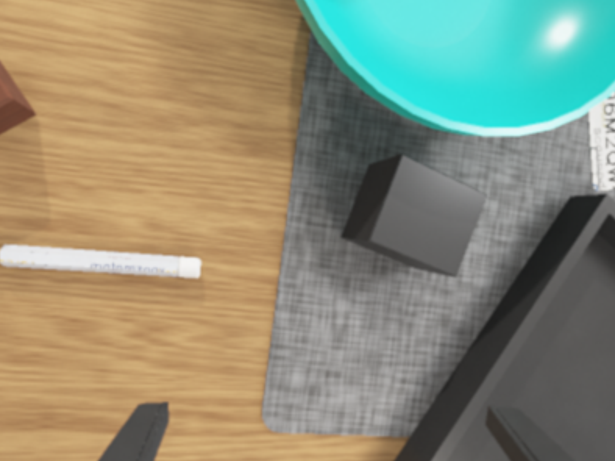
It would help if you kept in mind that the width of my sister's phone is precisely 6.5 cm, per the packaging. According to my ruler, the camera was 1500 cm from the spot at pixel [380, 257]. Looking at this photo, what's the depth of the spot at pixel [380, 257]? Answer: That 1500 cm doesn't fit this picture. I'd estimate 23.5 cm.
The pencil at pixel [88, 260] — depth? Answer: Roughly 18.8 cm from the viewpoint.
